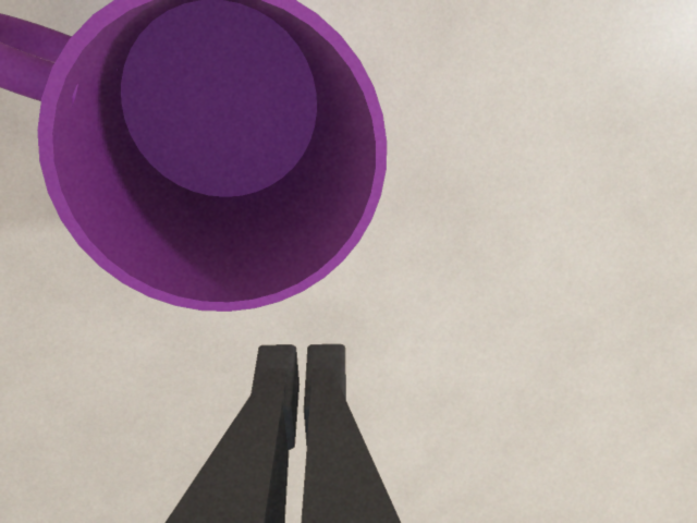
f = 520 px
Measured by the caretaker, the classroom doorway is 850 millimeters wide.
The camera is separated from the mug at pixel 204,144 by 213 millimeters.
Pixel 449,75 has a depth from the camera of 227 millimeters.
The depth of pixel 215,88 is 205 millimeters.
